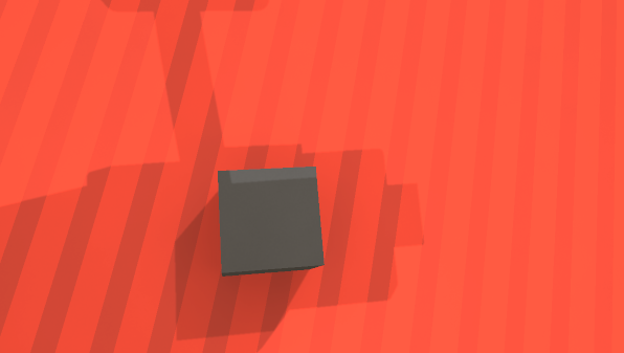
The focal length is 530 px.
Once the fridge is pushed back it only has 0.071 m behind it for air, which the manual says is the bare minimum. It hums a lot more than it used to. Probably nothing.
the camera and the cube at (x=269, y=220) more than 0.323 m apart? No.
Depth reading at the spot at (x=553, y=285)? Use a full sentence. The depth of the spot at (x=553, y=285) is 0.263 m.
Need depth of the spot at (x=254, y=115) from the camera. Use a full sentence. In camera coordinates, the spot at (x=254, y=115) has a depth of 0.258 m.
